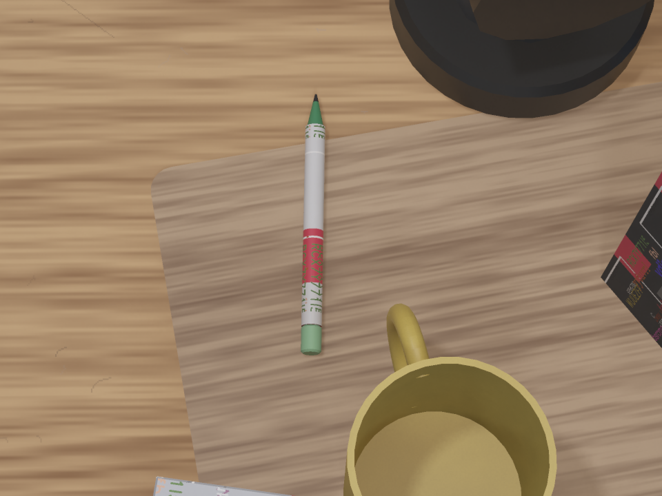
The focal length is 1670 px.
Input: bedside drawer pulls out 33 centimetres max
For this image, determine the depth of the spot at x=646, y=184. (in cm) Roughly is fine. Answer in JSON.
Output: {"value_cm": 84}
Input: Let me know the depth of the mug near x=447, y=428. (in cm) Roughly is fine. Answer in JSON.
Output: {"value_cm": 79}
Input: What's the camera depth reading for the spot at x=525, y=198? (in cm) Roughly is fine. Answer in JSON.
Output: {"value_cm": 83}
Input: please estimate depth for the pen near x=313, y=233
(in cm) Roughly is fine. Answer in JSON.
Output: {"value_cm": 82}
